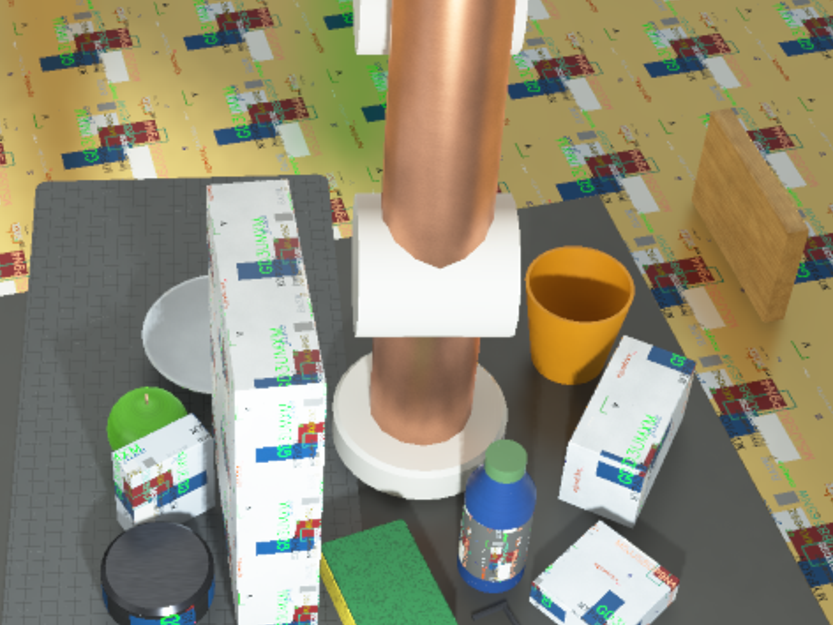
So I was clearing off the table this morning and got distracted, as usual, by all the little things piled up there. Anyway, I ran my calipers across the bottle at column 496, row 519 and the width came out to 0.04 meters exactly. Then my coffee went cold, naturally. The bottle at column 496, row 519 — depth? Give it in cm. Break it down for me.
True size ≈ 4.0 cm, as given
Endpoints: (462, 511), (532, 521)
Apparent size = √((532 − 462)² + (521 − 511)²) = 71 px
Focal length ≈ 1820 px
Distance from the camera = focal length × true size / apparent size = 1820 × 4.0 / 71 = 102.5 cm
